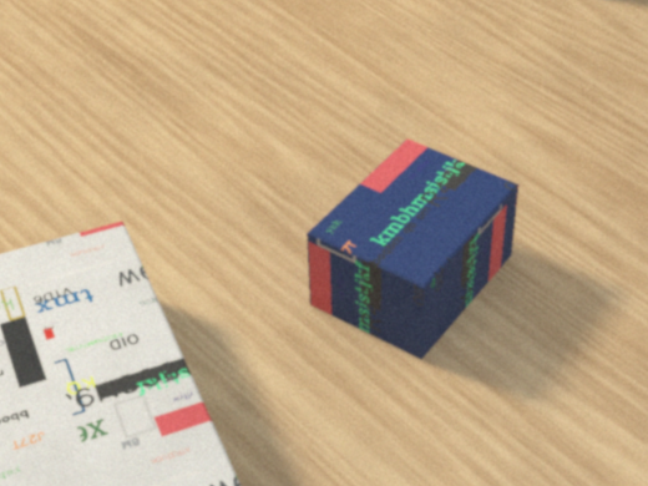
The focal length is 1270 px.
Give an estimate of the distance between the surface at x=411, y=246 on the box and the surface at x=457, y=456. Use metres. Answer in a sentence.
My estimate is 0.075 m.
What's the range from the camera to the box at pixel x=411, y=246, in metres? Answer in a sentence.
I'd estimate 0.445 m.
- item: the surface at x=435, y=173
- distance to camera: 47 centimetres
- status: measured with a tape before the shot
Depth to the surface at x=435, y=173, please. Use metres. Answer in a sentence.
That's given as 0.47 m.
